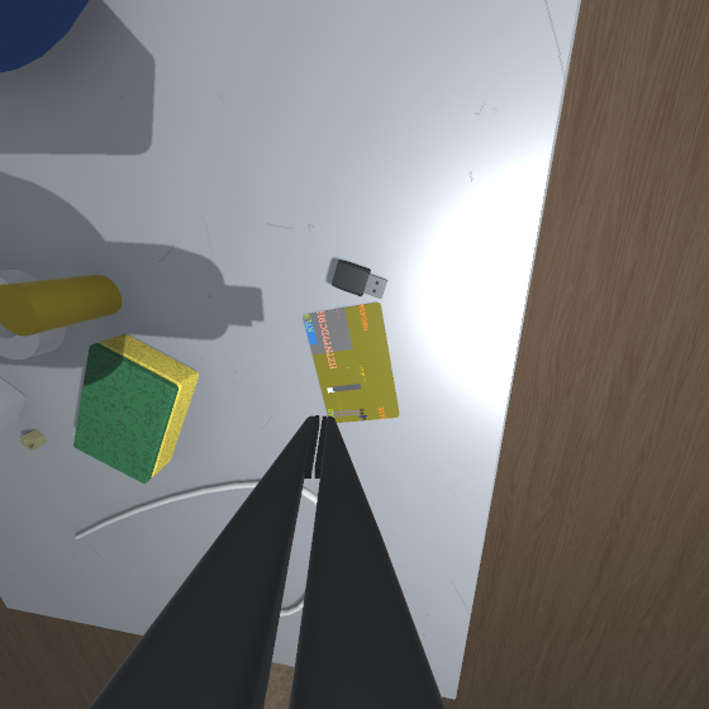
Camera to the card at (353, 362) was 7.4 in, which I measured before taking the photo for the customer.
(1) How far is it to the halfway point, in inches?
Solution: That would be 3.7 in.
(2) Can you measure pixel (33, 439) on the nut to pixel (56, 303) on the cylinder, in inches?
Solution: I get 6.4 in.
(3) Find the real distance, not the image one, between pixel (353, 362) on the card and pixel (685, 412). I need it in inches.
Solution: 47.2 in
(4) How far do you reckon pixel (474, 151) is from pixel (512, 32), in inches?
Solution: 1.7 in
